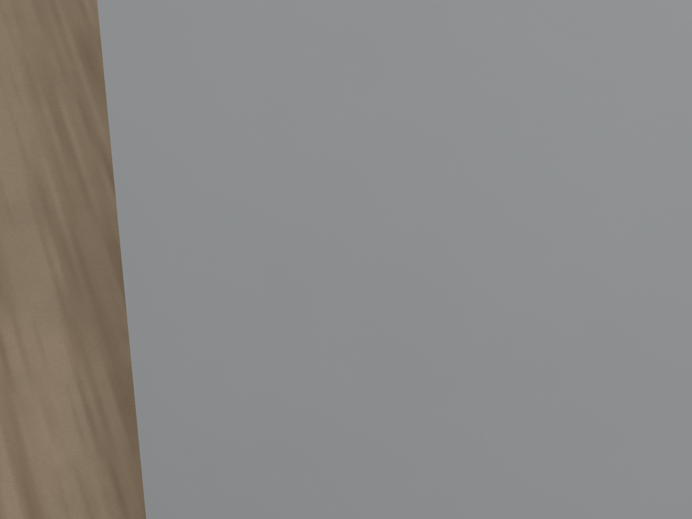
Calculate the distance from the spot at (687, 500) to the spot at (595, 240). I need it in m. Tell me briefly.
Around 0.069 m.

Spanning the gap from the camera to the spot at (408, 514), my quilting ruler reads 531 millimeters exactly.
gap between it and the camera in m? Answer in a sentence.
That's given as 0.531 m.

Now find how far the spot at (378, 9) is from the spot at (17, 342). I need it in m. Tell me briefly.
0.265 m

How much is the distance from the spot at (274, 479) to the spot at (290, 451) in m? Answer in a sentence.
I get 0.013 m.

